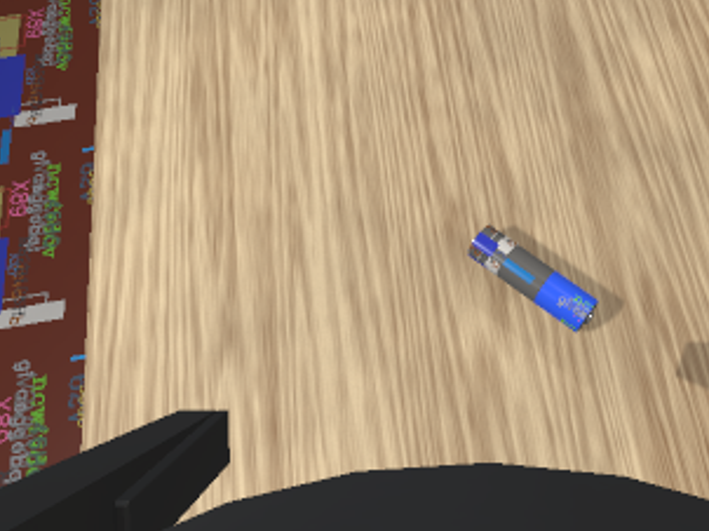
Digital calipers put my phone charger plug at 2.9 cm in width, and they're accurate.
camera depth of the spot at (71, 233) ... 133.7 cm
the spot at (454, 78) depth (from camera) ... 29.3 cm
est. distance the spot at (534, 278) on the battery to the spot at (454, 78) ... 10.1 cm
